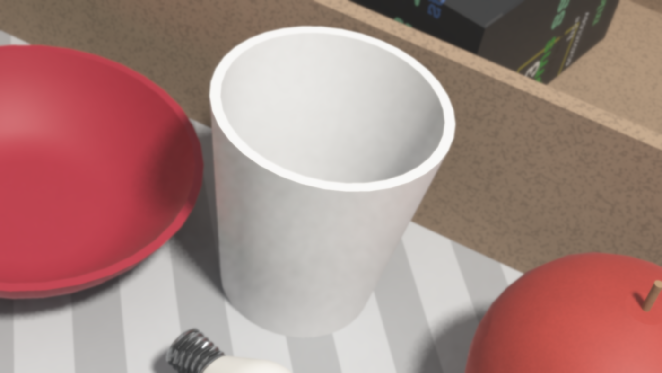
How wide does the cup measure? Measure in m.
0.067 m
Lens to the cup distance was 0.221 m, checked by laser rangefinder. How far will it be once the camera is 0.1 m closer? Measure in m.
0.121 m
